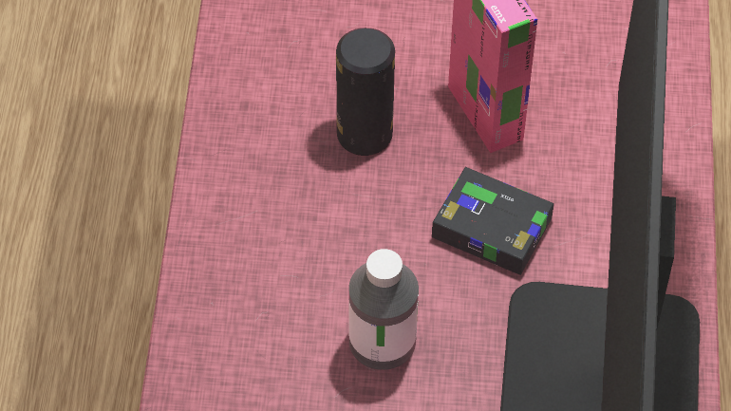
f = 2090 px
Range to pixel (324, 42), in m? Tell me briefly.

Its depth is about 2.05 m.

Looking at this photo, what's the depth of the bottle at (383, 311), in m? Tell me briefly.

Estimated at 1.77 m.

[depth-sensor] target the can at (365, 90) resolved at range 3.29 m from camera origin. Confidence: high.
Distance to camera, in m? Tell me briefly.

Using the given value, 3.29 m.

